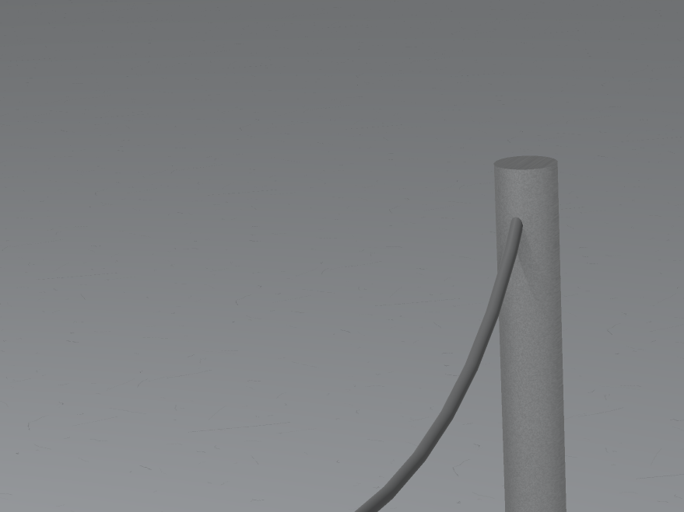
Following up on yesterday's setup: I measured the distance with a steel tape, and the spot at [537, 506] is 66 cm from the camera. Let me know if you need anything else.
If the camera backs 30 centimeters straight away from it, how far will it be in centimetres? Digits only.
96
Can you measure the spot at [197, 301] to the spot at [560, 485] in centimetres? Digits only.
72.7
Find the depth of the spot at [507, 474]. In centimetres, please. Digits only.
66.3
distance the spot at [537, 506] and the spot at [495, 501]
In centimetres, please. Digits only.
37.1
